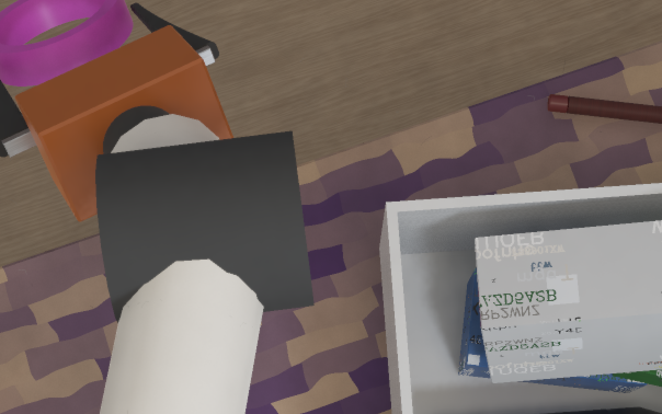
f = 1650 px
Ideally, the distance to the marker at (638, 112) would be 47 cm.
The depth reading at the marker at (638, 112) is 117 cm.
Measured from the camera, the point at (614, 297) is 96 cm away.
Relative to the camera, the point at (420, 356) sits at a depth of 115 cm.
